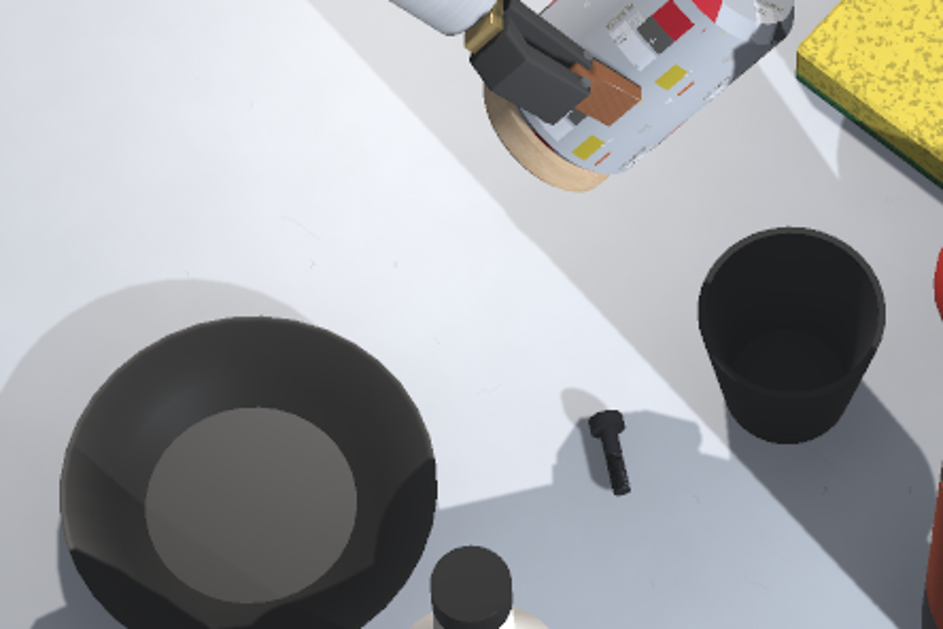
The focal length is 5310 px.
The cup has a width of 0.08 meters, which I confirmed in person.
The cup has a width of 0.08 meters.
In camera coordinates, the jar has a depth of 2.14 meters.
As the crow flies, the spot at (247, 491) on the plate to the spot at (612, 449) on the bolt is 0.16 meters.
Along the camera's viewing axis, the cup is 2.37 meters out.
